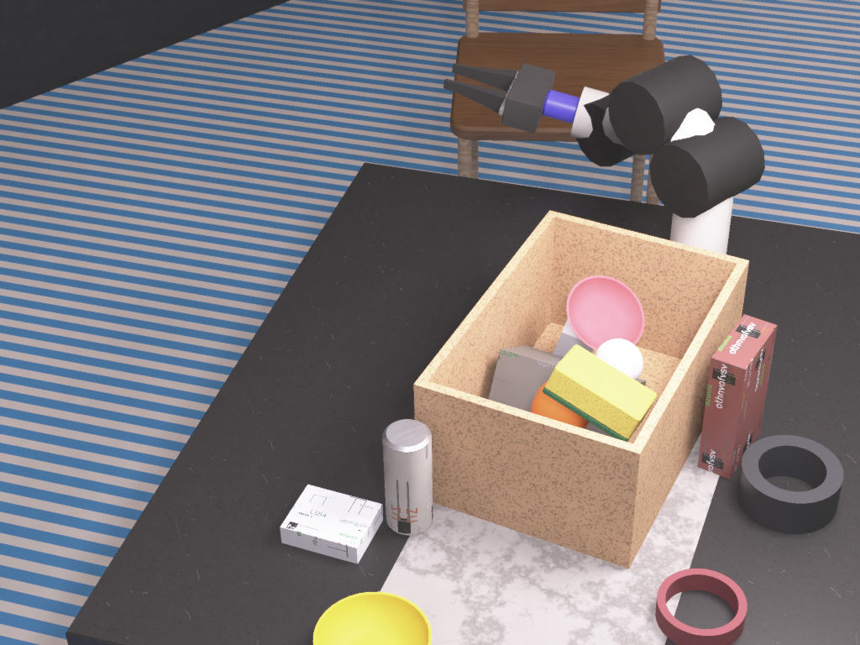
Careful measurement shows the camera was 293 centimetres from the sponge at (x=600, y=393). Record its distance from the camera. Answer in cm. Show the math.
Depth ~ 293.0 cm (given)
So the depth is 293.0 cm.
